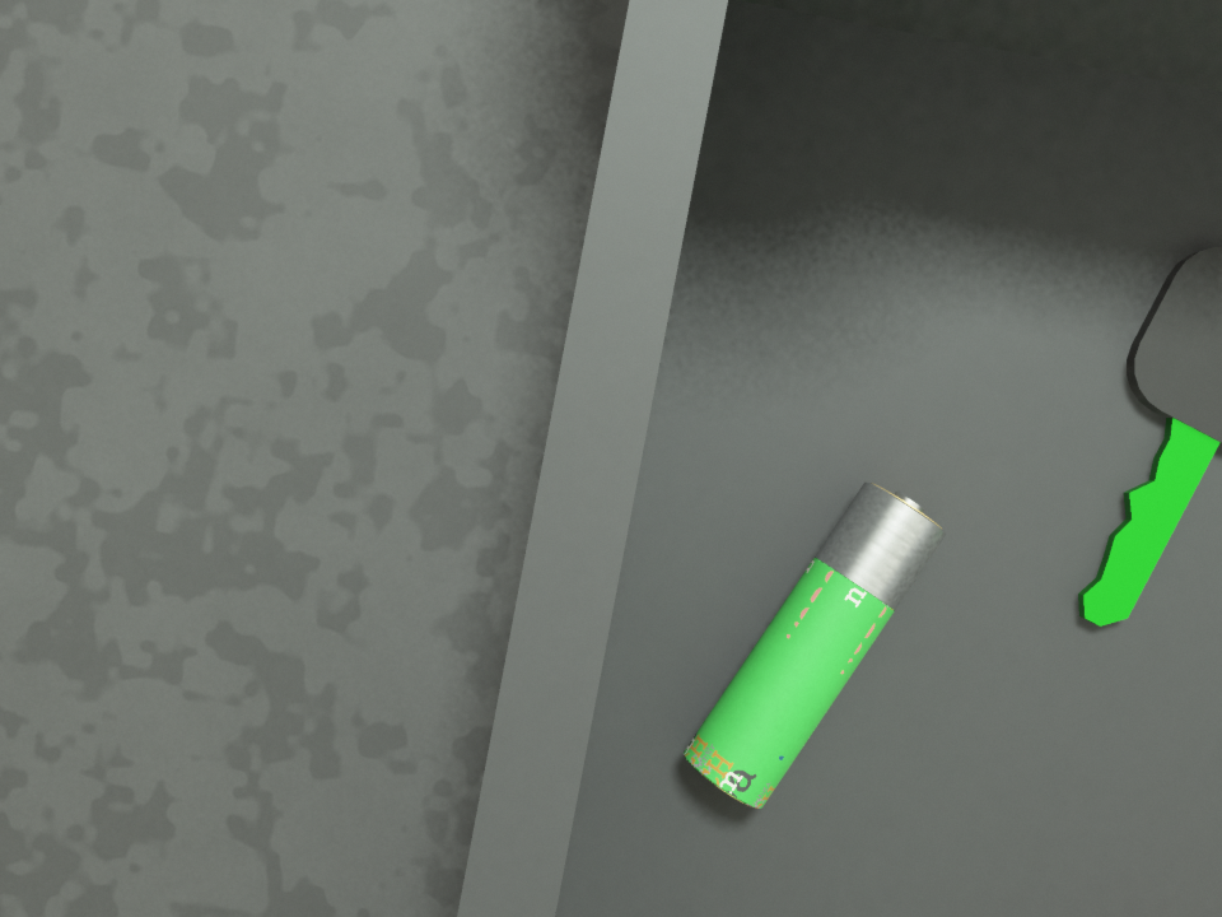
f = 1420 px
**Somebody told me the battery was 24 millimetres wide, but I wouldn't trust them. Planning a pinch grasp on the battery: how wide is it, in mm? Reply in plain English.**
That'd be about 14 millimetres.

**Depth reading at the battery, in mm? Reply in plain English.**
Roughly 207 millimetres.

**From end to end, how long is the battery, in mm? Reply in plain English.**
I make the battery about 51 millimetres.

